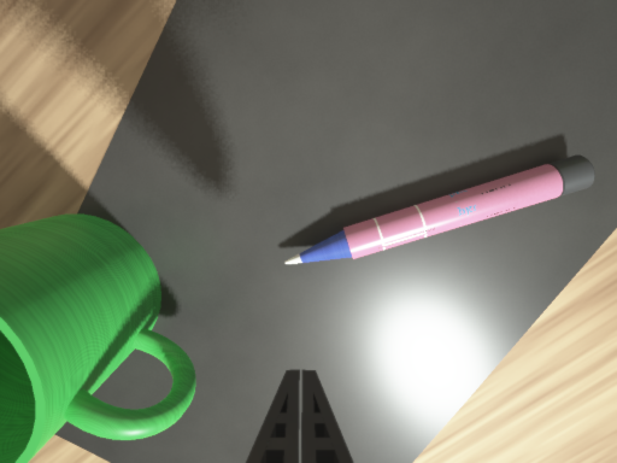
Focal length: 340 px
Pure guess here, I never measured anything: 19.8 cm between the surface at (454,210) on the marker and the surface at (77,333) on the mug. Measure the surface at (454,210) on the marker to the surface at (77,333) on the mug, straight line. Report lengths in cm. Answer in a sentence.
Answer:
The surface at (454,210) on the marker and the surface at (77,333) on the mug are 15.6 cm apart.
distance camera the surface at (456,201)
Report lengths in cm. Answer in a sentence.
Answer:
The camera is separated from the surface at (456,201) by 15.2 cm.
